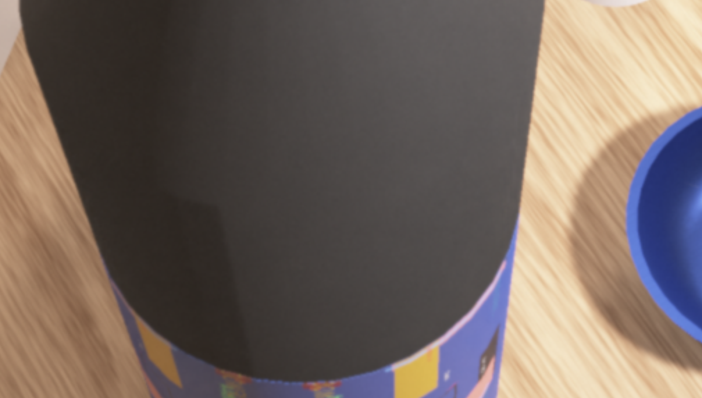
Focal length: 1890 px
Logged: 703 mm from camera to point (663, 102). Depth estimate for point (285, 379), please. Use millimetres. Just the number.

451

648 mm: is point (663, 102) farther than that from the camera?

yes

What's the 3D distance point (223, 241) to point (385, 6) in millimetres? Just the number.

65

